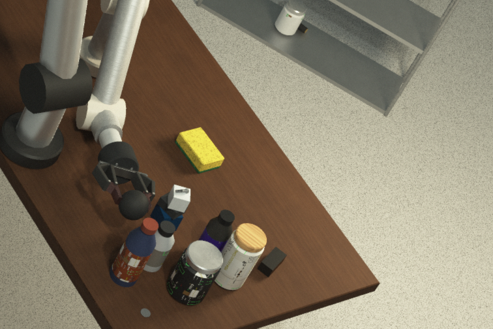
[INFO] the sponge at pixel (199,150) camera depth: 3.52 metres
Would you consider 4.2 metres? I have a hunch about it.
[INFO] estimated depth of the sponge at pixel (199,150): 3.52 metres
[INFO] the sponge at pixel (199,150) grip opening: 0.06 metres
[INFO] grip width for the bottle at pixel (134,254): 0.05 metres
